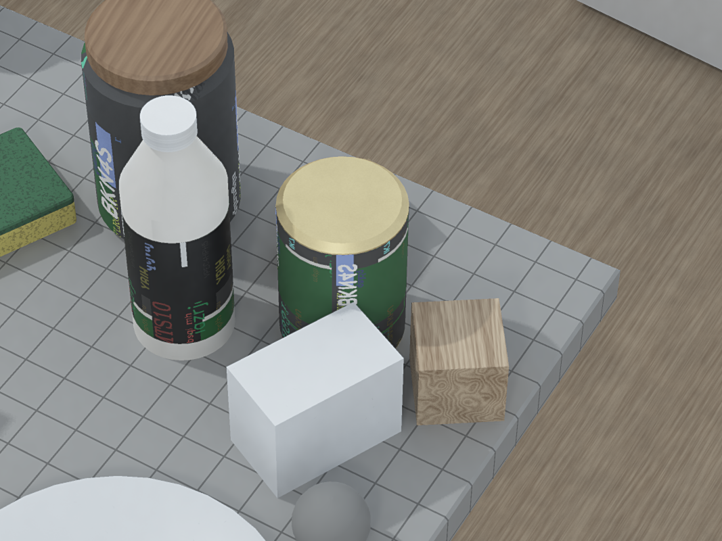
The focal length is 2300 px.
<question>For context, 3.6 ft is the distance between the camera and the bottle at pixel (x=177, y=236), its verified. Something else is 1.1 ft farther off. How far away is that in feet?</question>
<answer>4.7 ft.</answer>
